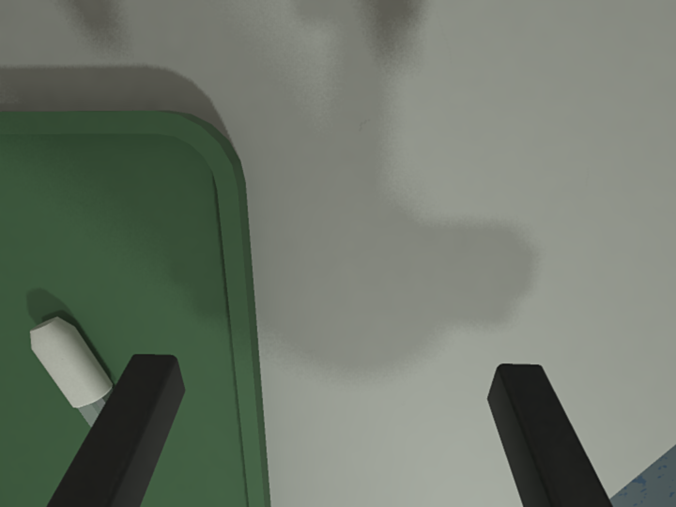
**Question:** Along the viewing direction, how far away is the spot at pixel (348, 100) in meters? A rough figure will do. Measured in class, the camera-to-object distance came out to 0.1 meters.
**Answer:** The answer is 0.1 meters.

